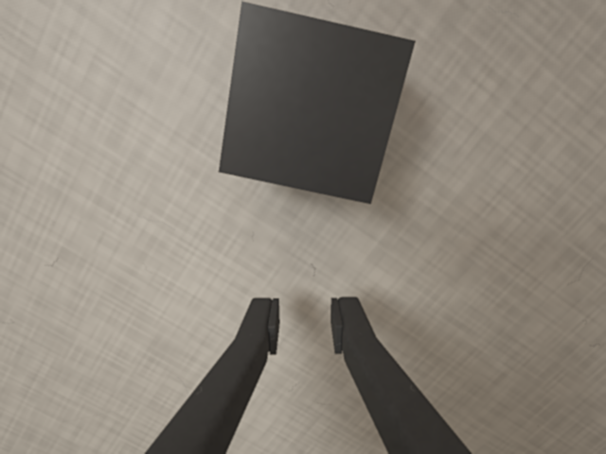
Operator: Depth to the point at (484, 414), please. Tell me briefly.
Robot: The depth is 179 millimetres.
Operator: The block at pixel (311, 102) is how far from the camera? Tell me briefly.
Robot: Close to 95 millimetres.
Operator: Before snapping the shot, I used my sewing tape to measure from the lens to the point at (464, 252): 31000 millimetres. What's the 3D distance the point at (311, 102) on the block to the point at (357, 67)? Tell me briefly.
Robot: Around 14 millimetres.
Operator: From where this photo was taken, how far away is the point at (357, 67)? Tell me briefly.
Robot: Somewhere near 92 millimetres.
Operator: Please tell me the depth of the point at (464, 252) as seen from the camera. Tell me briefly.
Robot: I think there's been a mix-up: it looks like 153 millimetres, not 31000 millimetres.
